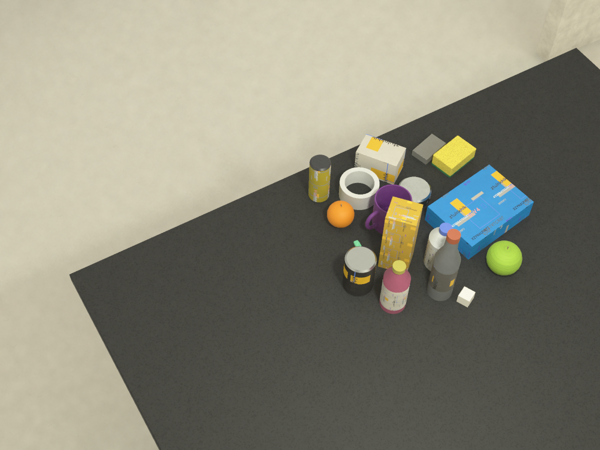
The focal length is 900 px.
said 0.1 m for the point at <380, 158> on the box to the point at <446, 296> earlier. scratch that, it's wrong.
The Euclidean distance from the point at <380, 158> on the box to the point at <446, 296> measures 0.4 m.
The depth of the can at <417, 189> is 2.3 m.
